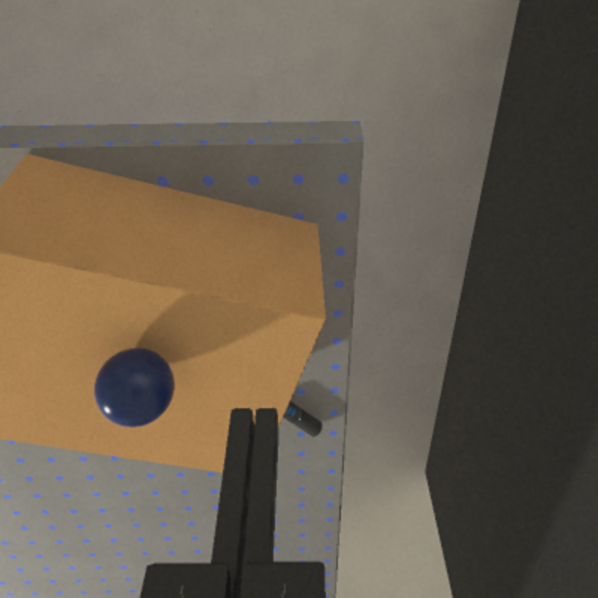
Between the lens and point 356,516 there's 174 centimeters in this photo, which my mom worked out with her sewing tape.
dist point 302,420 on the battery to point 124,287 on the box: 21 centimeters
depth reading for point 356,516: 174 centimeters
